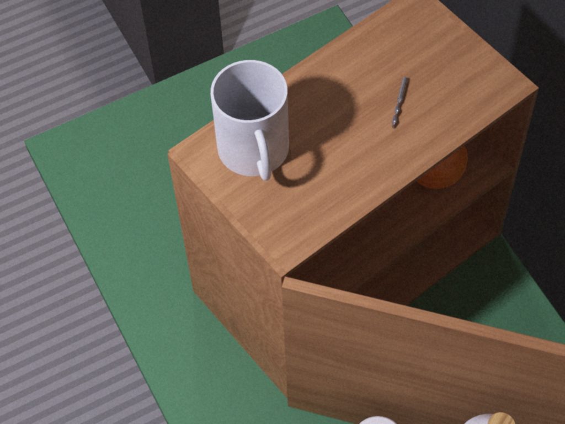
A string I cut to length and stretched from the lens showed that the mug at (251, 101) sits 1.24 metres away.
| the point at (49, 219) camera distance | 2.28 metres. |
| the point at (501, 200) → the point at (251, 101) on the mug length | 0.38 metres. |
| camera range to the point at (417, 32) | 1.31 metres. |
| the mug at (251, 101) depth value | 1.24 metres. |
